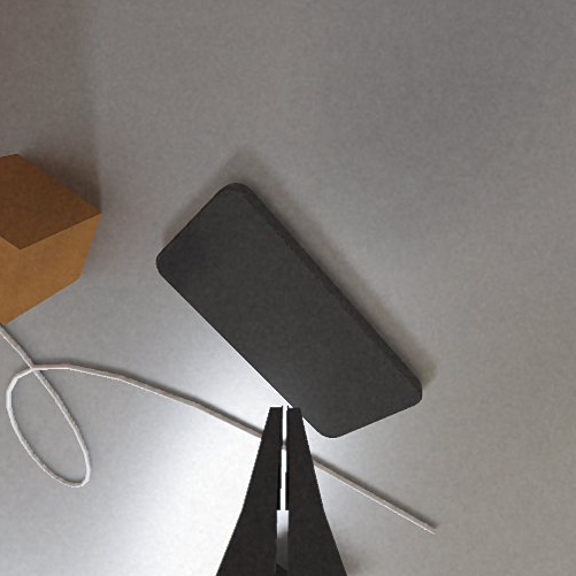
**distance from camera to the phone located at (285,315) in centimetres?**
I'd estimate 21.2 cm.

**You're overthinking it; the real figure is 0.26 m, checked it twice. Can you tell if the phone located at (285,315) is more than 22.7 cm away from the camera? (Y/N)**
Y

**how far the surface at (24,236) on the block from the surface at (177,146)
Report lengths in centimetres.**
I get 10.1 cm.

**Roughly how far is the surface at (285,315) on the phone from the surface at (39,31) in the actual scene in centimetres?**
It comes to 21.8 cm.

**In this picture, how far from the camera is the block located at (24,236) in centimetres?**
The depth is 22.5 cm.

